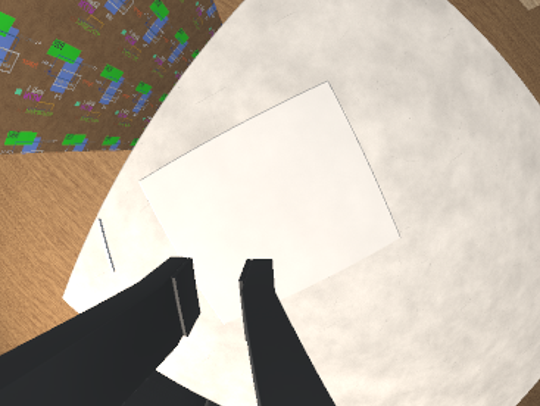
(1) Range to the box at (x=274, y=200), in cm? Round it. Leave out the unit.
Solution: 21
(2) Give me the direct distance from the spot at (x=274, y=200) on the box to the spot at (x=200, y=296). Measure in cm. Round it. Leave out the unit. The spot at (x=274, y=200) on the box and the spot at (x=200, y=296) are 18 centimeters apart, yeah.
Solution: 18
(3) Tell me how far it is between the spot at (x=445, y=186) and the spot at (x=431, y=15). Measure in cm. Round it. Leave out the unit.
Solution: 21
